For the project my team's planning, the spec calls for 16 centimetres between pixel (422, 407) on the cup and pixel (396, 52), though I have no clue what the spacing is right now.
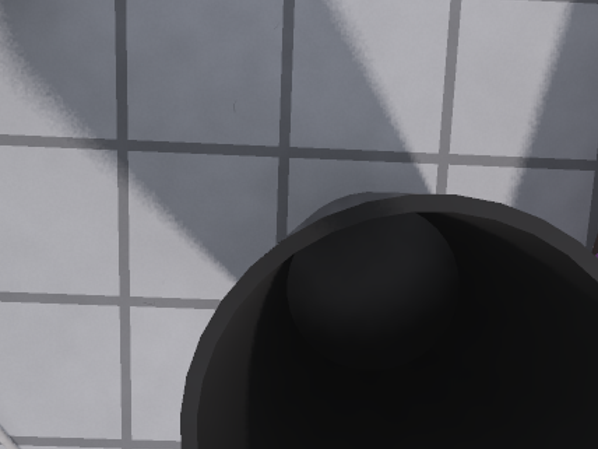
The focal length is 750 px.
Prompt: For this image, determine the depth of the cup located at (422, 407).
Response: Seen from the camera, the cup located at (422, 407) lies at a depth of 21.7 centimetres.

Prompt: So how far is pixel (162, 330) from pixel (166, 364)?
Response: From pixel (162, 330) to pixel (166, 364) it is 1.2 centimetres.

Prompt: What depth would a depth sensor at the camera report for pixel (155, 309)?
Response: Relative to the camera, pixel (155, 309) sits at a depth of 24.7 centimetres.

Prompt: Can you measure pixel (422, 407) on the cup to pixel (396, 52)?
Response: Between pixel (422, 407) on the cup and pixel (396, 52), the distance is 10.8 centimetres.

